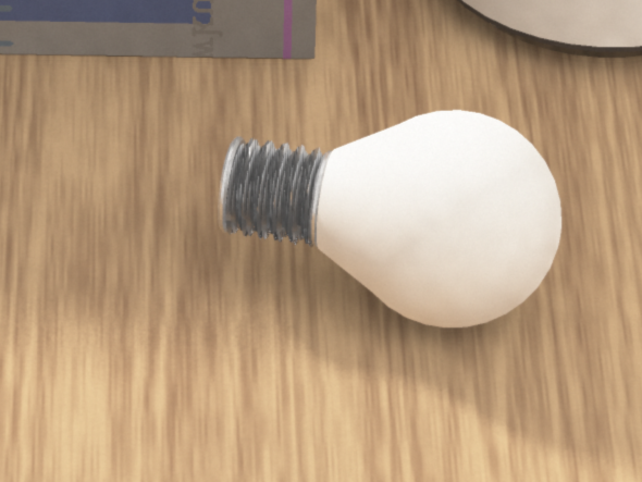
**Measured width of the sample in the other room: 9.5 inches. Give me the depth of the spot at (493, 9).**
26 inches

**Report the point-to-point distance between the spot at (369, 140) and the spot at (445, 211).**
0.7 inches

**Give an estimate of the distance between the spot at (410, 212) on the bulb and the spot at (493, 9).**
2.9 inches

